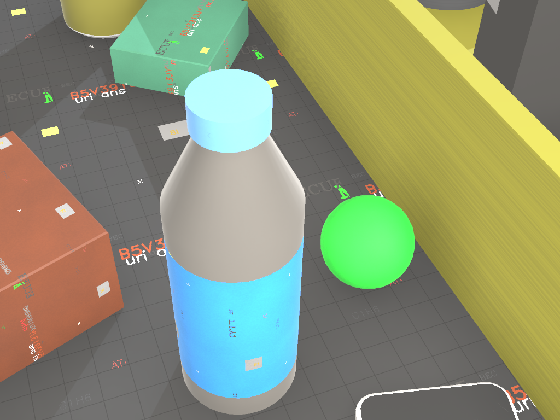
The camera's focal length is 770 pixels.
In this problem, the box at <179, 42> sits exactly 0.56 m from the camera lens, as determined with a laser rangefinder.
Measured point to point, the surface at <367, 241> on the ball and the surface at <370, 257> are 0.008 m apart.
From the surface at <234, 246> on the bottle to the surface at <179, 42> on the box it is 0.299 m.
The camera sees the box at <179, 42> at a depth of 0.56 m.
